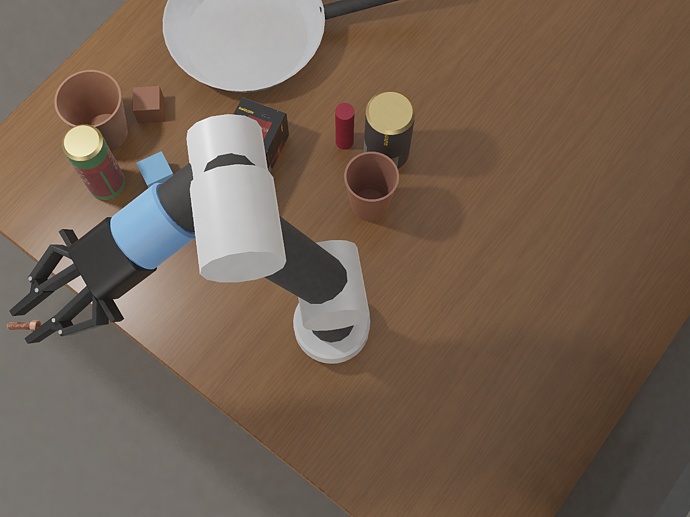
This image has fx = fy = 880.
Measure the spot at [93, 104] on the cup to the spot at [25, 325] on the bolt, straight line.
approx. 0.425 metres
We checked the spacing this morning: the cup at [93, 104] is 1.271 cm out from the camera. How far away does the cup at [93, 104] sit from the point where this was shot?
It looks closer to 1.271 metres, so I'd double-check that 1.271 cm.
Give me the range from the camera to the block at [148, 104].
approx. 1.261 metres
